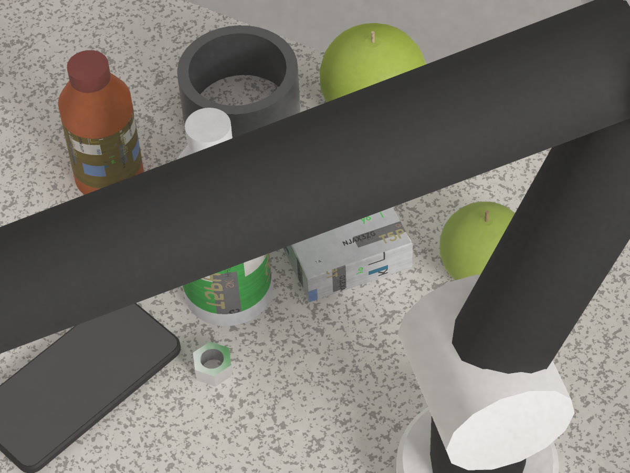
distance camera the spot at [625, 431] 47.4 in
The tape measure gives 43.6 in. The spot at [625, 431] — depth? 43.6 in
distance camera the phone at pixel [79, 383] 44.6 in
